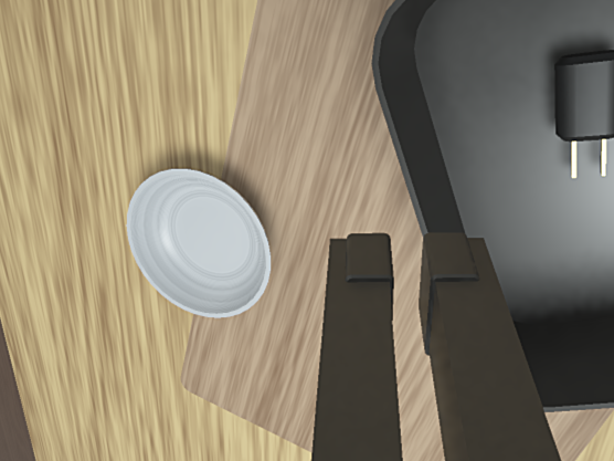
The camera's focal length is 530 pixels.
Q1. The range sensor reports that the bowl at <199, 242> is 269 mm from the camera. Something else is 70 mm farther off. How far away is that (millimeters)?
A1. 339 mm

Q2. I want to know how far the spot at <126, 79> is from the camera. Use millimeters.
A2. 253 mm

